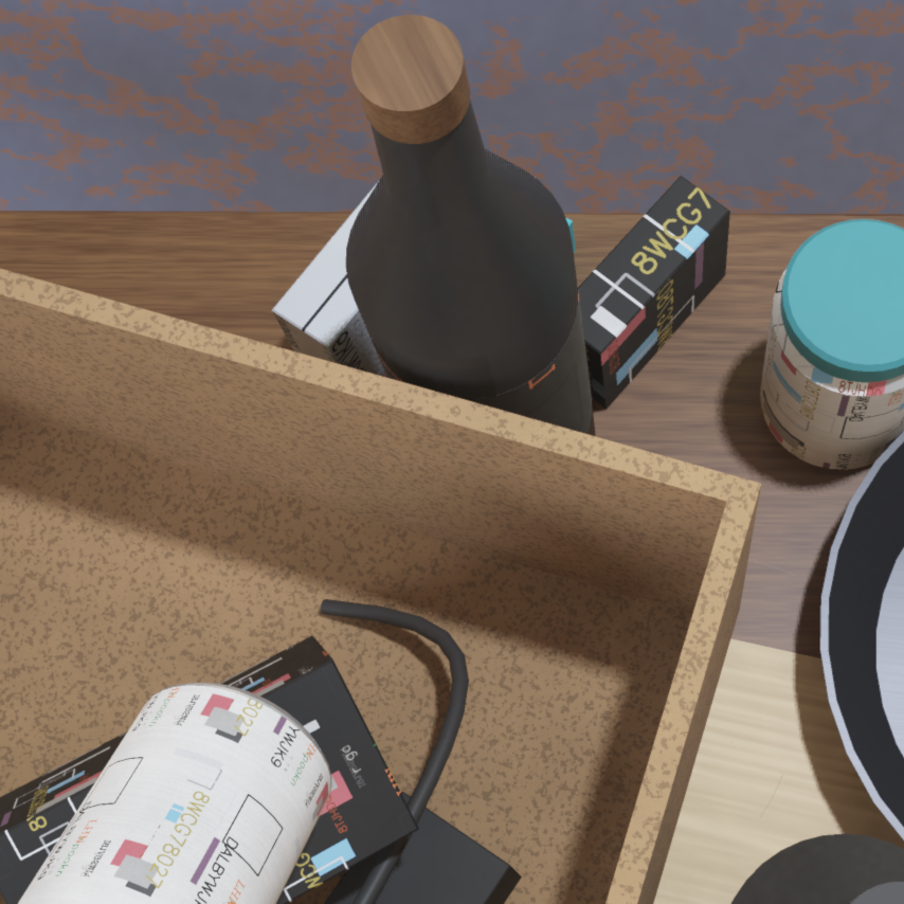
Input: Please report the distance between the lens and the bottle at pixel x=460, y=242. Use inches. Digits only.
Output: 19.6
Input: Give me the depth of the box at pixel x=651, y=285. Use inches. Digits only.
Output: 26.6
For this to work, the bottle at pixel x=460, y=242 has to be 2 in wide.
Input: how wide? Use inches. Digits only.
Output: 2.8
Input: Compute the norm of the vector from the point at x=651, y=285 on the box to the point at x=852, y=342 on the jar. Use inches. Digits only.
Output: 4
